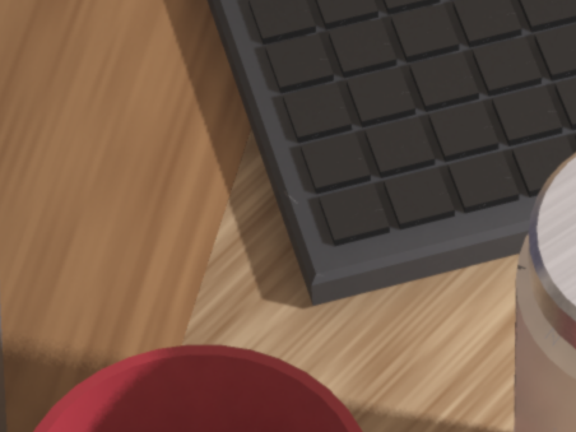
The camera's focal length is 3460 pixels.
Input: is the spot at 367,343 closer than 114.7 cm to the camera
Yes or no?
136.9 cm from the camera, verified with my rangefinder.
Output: No
